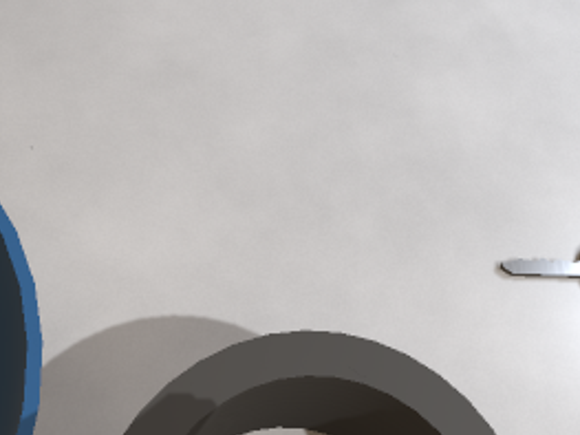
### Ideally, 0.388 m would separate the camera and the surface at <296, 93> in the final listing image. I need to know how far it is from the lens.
Relative to the camera, the surface at <296, 93> sits at a depth of 0.295 m.

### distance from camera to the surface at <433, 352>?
In camera coordinates, the surface at <433, 352> has a depth of 0.261 m.

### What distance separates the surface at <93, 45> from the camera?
Measured from the camera, the surface at <93, 45> is 0.291 m away.

